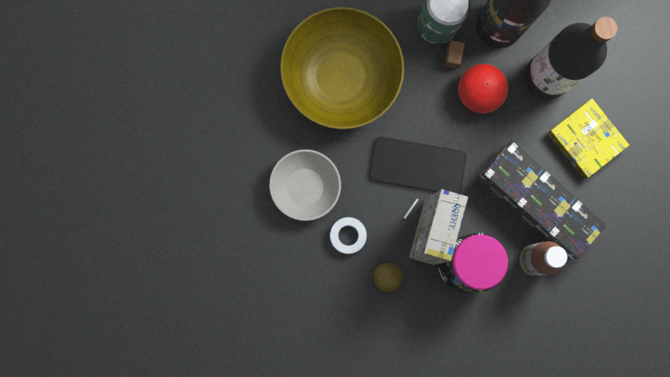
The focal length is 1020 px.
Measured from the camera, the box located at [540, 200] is 1.55 meters away.
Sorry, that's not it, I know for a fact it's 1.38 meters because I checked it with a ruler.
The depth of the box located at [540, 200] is 1.38 meters.
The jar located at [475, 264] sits 1.31 meters from the camera.
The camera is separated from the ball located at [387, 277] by 1.38 meters.
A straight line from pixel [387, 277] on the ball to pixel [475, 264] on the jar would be 0.13 meters long.
